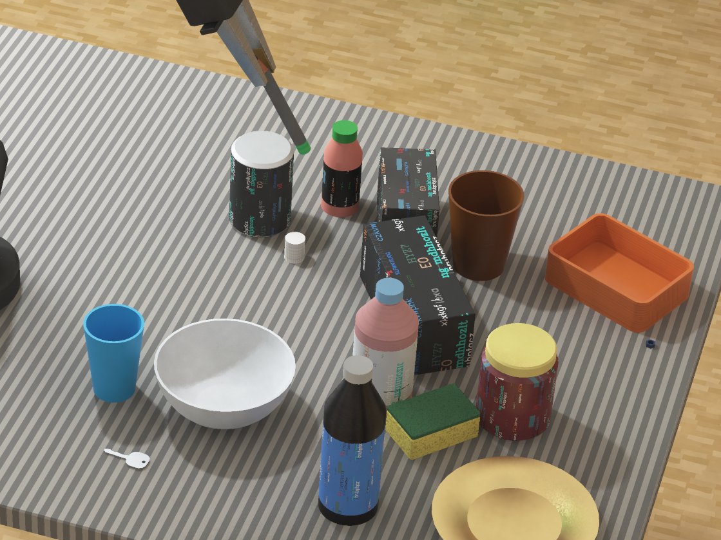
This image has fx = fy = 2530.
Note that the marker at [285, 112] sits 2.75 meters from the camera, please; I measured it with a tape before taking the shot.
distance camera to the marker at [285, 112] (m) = 2.75
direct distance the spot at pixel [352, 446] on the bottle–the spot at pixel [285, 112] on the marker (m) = 0.4
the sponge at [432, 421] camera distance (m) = 2.74
